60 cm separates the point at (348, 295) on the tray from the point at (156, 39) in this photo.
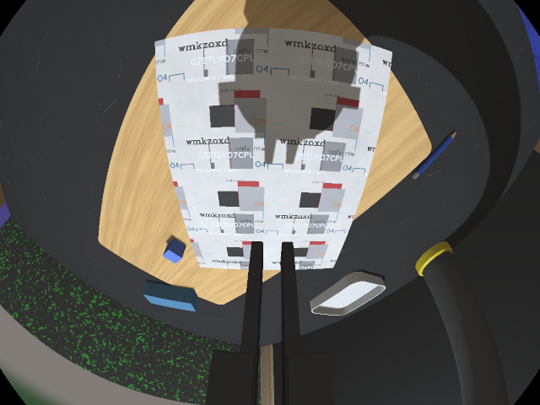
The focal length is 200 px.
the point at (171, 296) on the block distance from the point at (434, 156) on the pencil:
56.4 cm
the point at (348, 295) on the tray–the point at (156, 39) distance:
60 cm
